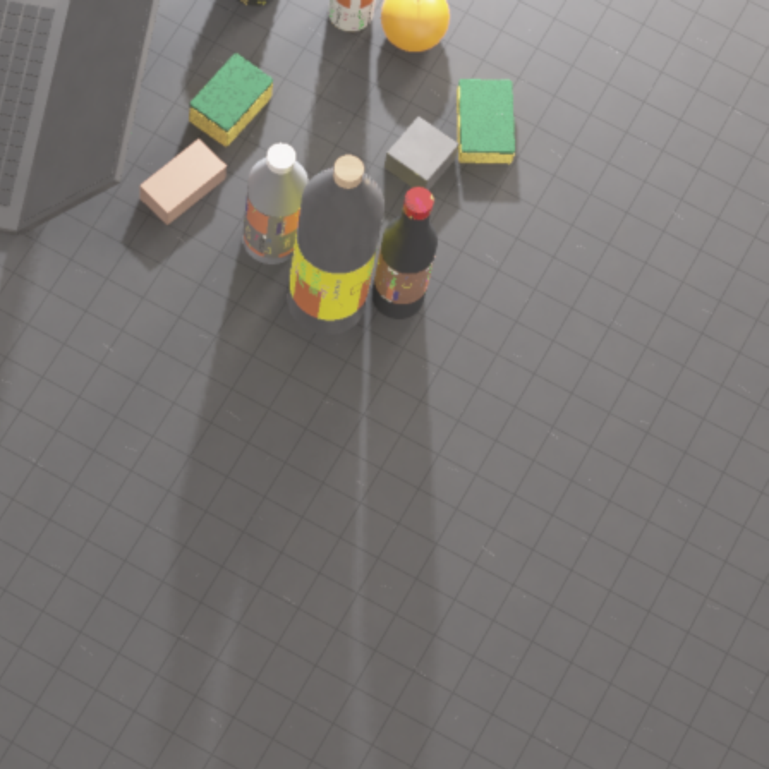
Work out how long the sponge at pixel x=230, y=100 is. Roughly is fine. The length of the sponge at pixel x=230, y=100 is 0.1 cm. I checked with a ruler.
I think there's been a mix-up: it looks like 0.1 metres, not 0.1 cm.

